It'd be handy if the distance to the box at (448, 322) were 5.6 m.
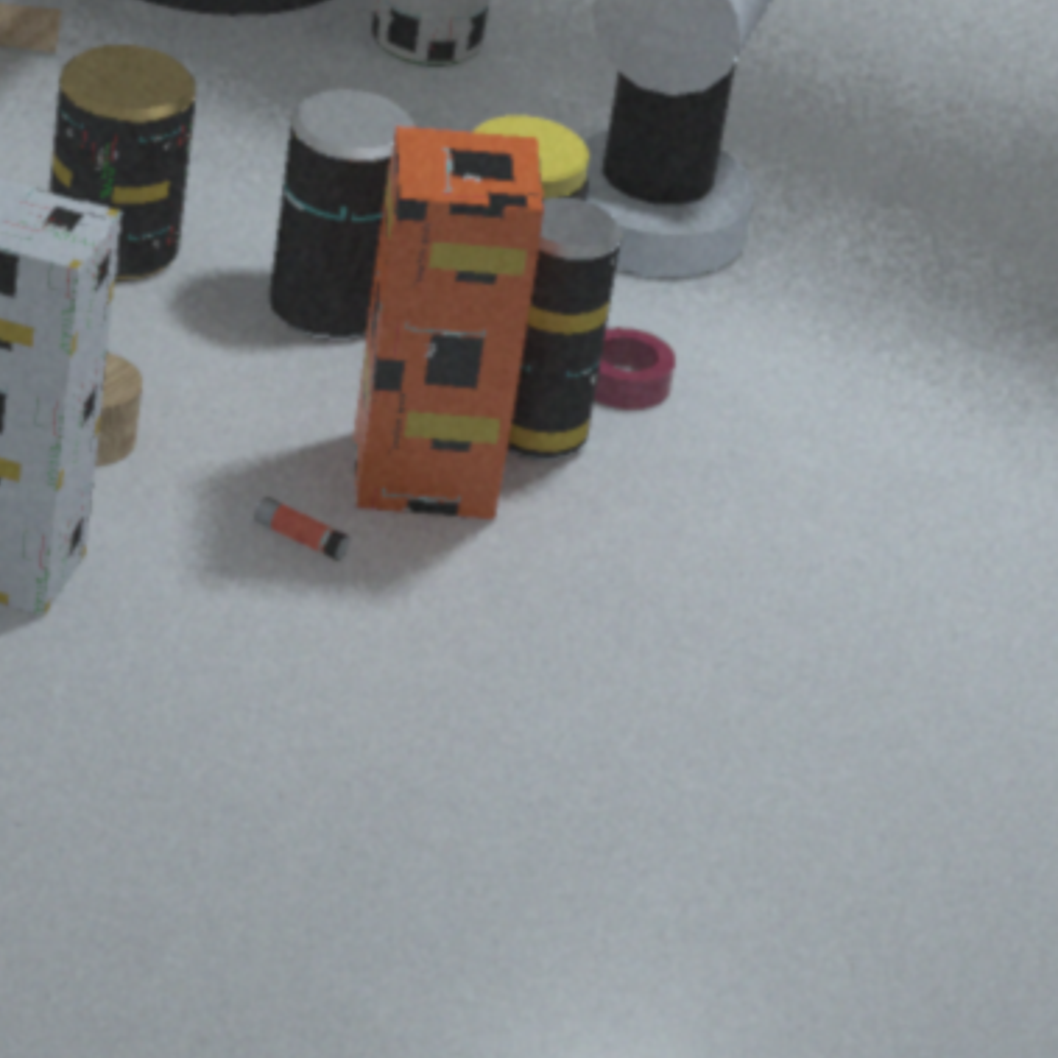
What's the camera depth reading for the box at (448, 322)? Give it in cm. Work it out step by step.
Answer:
Actual span ≈ 7.7 cm
Edges: (372, 312), (524, 333)
Span in the image = √((524 − 372)² + (333 − 312)²) = 153 px
Focal length ≈ 5360 px
Depth = focal length × actual span ÷ span in the image = 5360 × 7.7 ÷ 153 = 269.8 cm
